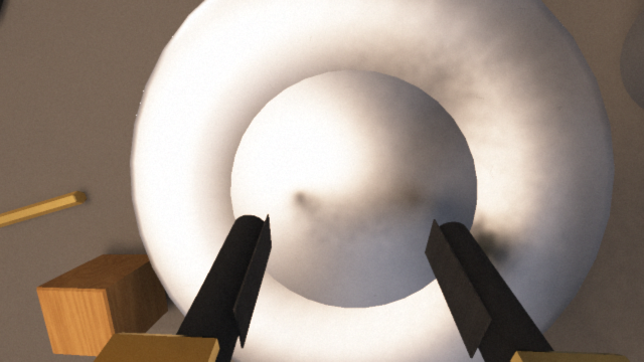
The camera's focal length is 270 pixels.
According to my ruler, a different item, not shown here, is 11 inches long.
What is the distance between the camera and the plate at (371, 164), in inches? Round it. 5 inches
